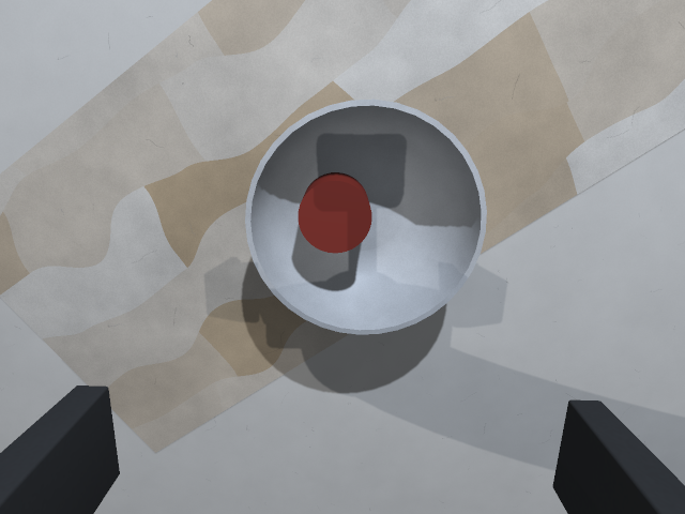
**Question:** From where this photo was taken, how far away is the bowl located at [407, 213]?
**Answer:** About 11 in.

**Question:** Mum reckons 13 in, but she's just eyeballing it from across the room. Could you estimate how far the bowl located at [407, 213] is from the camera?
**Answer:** I'd say 11 in.

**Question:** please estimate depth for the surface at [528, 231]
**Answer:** It's roughly 12 in from the lens.

